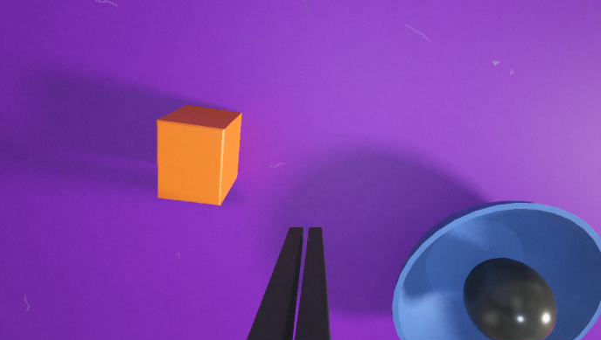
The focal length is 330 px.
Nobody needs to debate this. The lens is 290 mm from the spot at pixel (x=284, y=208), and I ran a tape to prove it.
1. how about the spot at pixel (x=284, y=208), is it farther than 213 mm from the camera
yes
